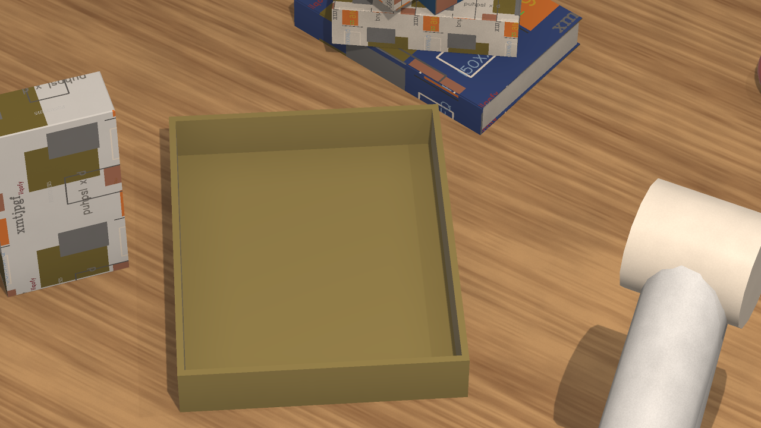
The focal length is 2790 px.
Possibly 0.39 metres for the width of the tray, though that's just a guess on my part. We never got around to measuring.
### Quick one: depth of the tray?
2.06 metres

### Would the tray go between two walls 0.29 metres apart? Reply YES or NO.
YES

